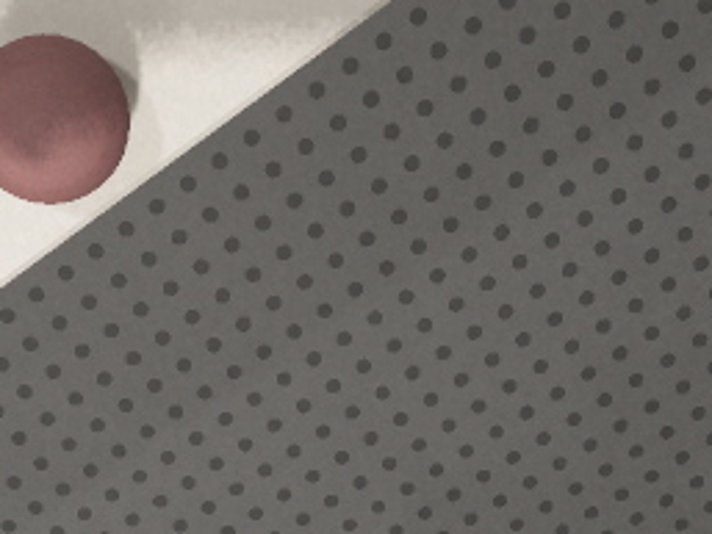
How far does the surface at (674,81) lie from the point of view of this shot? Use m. 1.099 m or so.
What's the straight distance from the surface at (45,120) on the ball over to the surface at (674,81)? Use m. approx 0.948 m
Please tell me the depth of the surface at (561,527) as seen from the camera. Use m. Approximately 1.206 m.
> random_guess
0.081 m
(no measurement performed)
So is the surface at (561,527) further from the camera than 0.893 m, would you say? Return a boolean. True
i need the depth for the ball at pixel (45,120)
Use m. The depth is 0.234 m.
